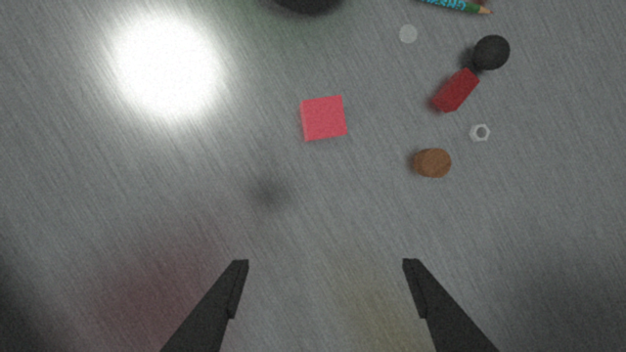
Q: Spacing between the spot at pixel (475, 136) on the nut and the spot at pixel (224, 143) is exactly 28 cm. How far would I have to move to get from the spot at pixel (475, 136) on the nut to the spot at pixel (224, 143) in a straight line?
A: 28 cm.
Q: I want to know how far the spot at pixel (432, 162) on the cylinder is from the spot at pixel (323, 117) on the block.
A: 12.9 cm.
